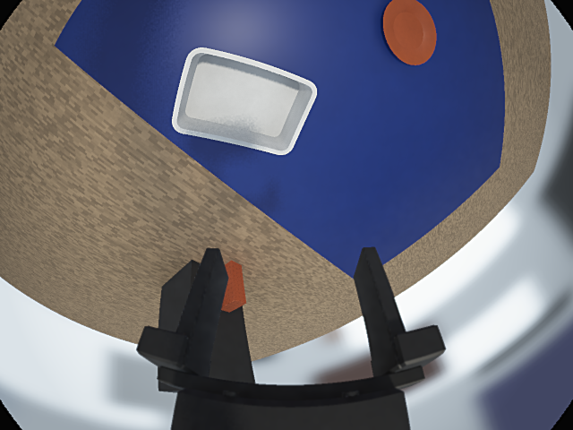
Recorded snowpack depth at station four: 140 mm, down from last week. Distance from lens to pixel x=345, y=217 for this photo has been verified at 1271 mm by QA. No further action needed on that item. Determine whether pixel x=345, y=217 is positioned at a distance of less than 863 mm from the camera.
no

